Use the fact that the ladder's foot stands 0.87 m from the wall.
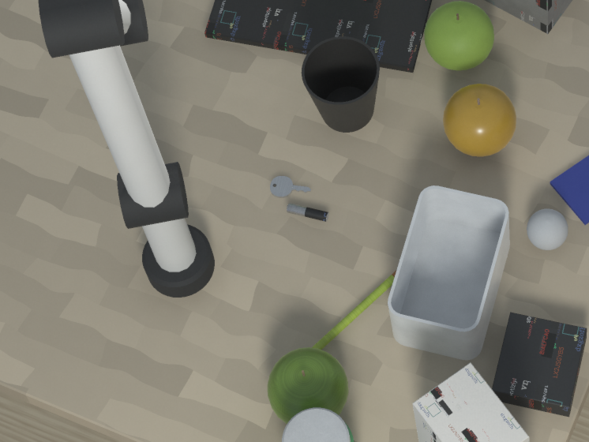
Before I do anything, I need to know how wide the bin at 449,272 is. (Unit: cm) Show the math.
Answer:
Distance: about 198.7 cm
Edges: (400, 258), (498, 285)
Apparent size = sqrt((498 - 400)^2 + (285 - 258)^2) = 102 px
Focal length: about 1970 px
True size = distance * apparent size / focal length = 198.7 * 102 / 1970 = 10.3 cm
